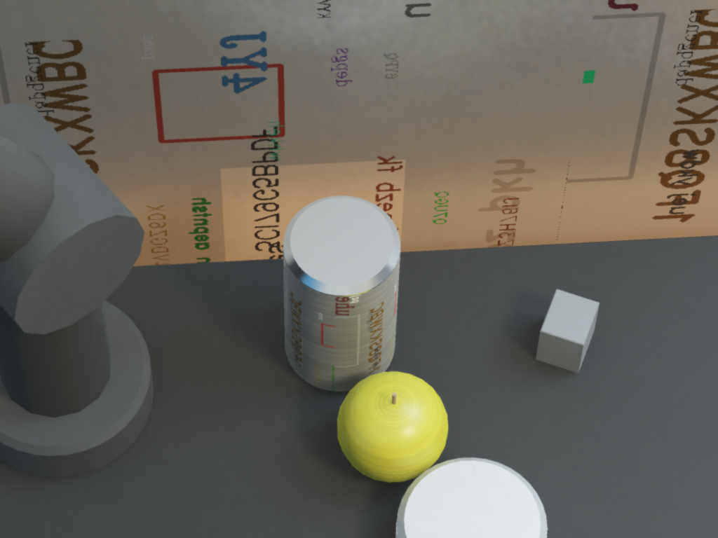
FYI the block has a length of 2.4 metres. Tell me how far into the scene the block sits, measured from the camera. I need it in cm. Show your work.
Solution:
2.4 metres can't be right, so I'll go by the picture.
Actual size ≈ 4.5 cm
Opposite edges: (555, 365), (578, 296)
Apparent size = sqrt((578 - 555)^2 + (365 - 296)^2) = 73 px
Focal length ≈ 2520 px
Distance from the camera = focal length * actual size / apparent size = 2520 * 4.5 / 73 = 155.3 cm
